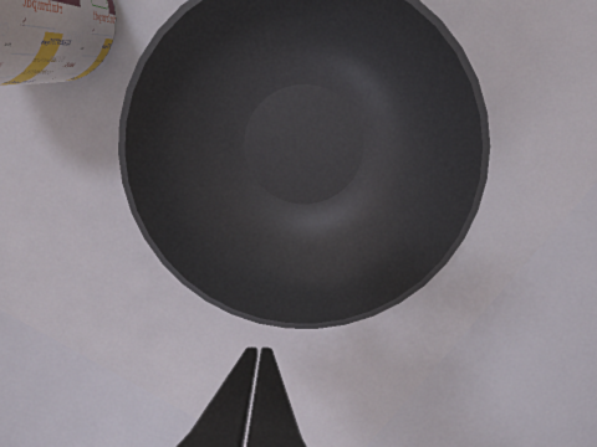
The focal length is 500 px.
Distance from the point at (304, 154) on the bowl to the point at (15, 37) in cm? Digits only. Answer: 14
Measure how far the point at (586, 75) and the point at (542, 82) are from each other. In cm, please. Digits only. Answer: 2
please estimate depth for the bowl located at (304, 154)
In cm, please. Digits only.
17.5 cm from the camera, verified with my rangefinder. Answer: 17.5
